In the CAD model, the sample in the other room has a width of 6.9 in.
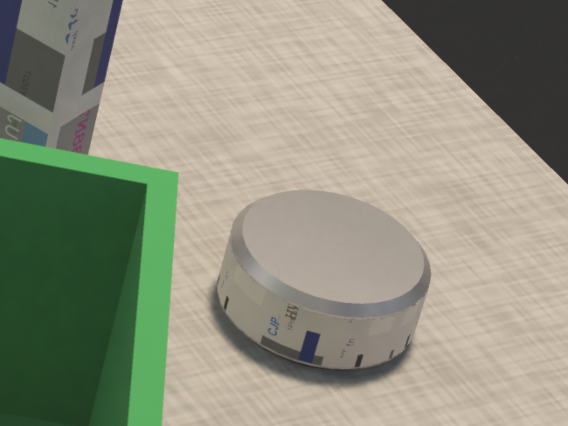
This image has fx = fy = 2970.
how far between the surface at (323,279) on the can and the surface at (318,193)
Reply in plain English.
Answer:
It's about 2.4 in.
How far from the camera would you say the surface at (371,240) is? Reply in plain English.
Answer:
Depth: 48.5 in.
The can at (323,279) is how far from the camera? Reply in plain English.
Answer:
The can at (323,279) sits about 47.3 in away.
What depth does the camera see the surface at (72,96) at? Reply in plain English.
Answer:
Looks like 47.5 in.
